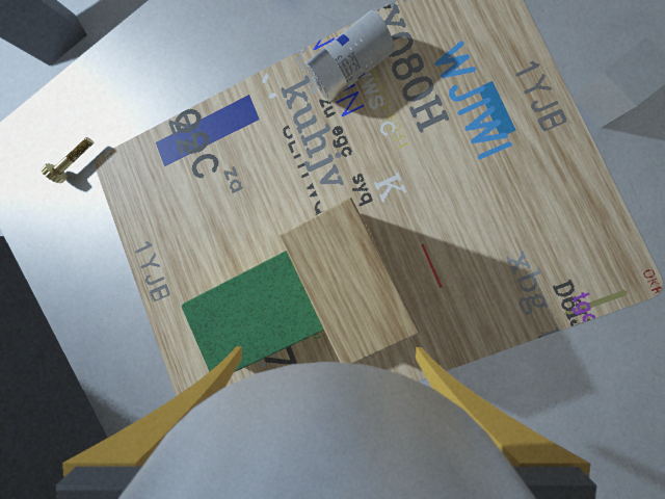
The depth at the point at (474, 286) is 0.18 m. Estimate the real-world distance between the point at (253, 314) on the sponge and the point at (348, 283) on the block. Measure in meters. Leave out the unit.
0.06

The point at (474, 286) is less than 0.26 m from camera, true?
Yes.

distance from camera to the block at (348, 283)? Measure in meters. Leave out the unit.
0.14

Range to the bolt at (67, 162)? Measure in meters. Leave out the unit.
0.21

